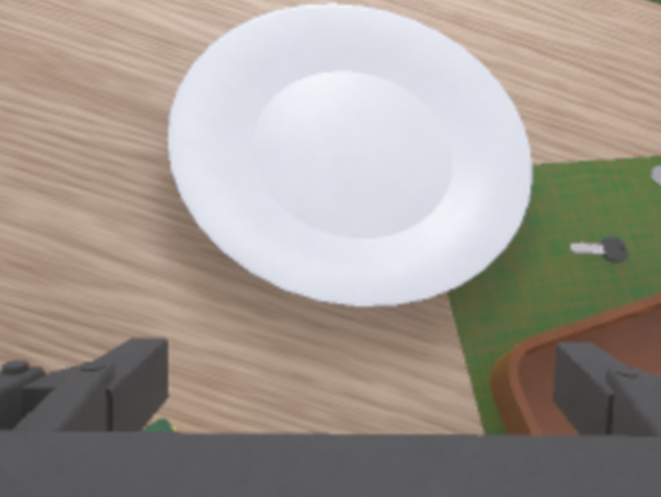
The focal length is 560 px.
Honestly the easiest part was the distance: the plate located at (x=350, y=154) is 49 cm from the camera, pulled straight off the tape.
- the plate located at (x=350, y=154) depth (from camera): 49 cm
